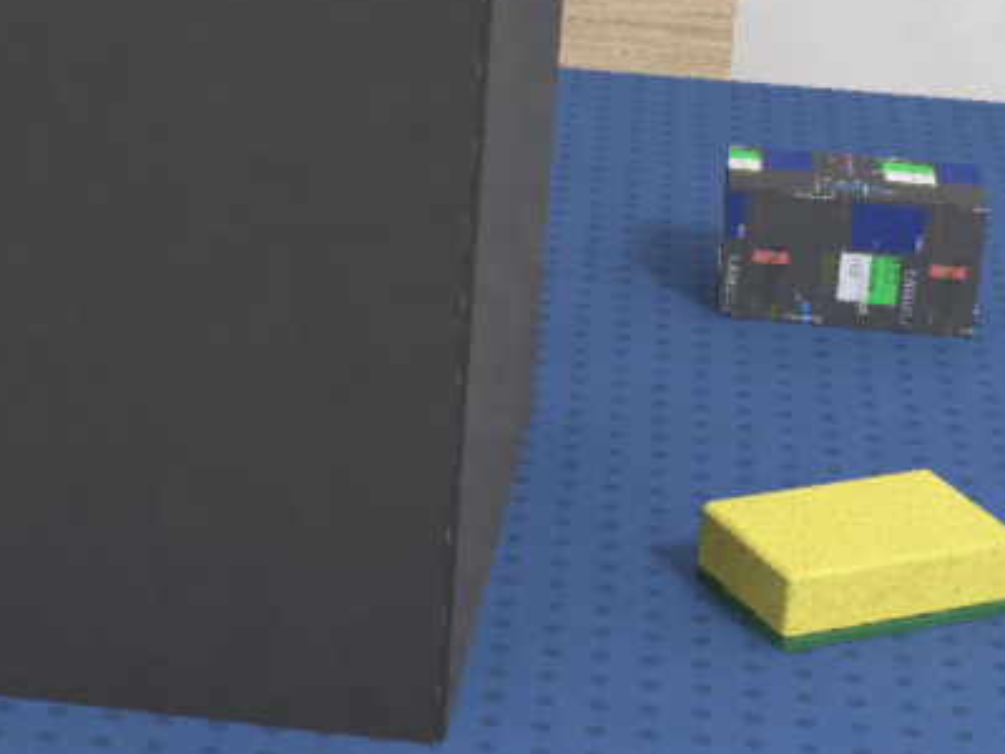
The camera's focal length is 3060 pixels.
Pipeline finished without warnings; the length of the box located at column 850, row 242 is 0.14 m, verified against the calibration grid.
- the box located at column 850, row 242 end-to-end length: 0.14 m
